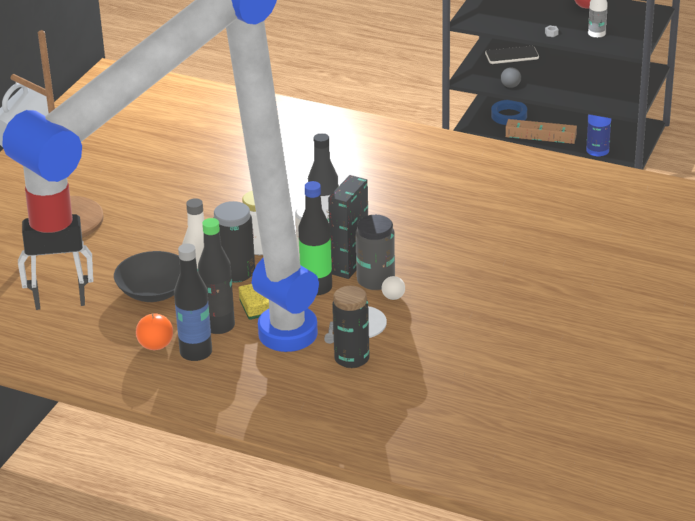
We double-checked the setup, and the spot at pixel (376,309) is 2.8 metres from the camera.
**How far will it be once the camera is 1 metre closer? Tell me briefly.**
Going by the figure you gave, it's 1.8 metres.

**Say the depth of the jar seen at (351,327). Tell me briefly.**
The camera is 2.65 metres from the jar seen at (351,327).

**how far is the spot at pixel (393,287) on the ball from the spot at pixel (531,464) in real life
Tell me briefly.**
Straight line: 0.4 metres.

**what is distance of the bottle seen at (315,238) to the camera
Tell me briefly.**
The camera is 2.78 metres from the bottle seen at (315,238).

